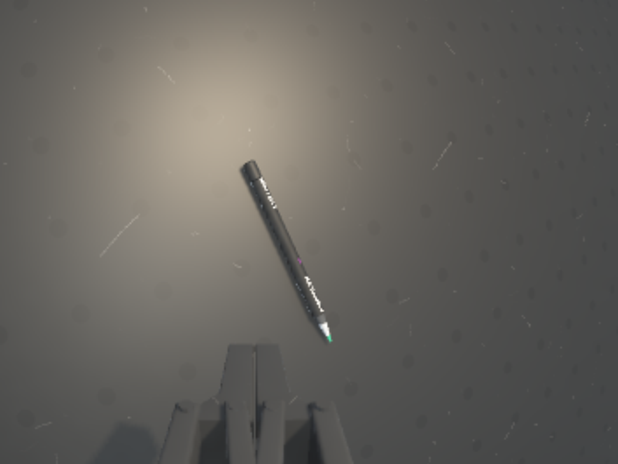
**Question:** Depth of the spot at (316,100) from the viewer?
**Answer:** 33.3 centimetres

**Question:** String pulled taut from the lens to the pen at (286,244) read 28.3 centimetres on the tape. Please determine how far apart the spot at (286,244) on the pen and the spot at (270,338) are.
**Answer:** 5.7 centimetres

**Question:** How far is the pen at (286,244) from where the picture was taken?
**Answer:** 28.3 centimetres

